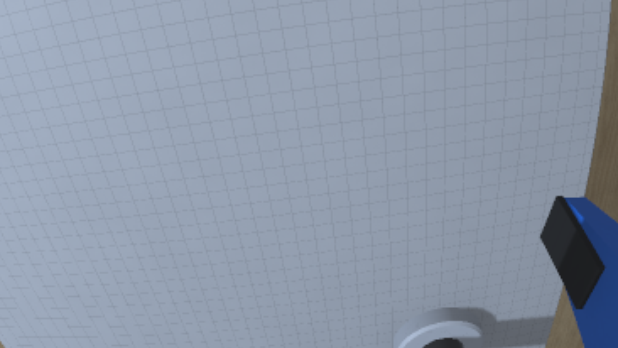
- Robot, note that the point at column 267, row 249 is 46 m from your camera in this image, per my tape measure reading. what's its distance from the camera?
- About 45.8 centimeters, going by the photo. Is 46 m a typo?
